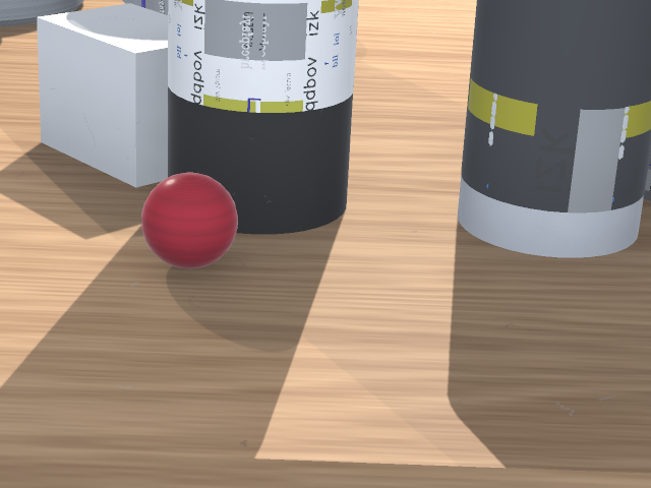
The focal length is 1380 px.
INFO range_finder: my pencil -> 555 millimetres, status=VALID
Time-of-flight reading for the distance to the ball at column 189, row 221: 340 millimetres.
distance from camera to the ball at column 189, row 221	340 millimetres.
